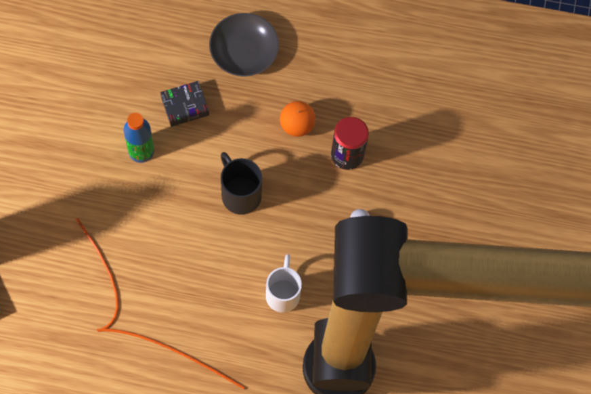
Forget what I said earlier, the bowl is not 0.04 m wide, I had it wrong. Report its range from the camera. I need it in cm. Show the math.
Real size ~ 14.0 cm
Edge pixels: (209, 44), (278, 44)
Apparent size = 278 - 209 = 69 px
Focal length ~ 1410 px
Depth = focal length * real size / apparent size = 1410 * 14.0 / 69 = 286.1 cm
